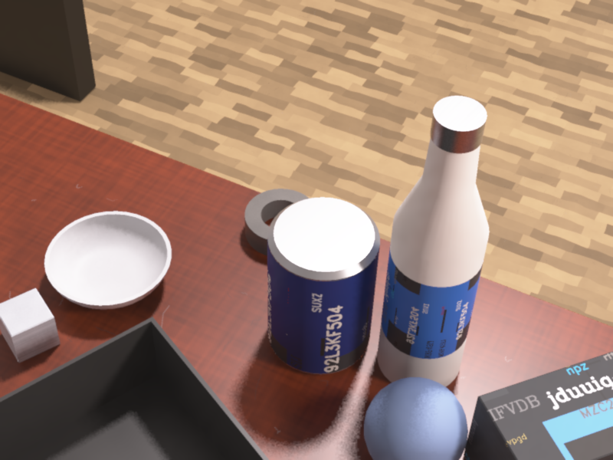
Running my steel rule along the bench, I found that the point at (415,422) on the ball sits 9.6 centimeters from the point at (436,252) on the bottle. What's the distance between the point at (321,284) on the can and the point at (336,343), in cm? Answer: 5.9
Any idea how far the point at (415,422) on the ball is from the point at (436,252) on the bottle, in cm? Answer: 9.6
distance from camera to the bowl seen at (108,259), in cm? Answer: 74.4
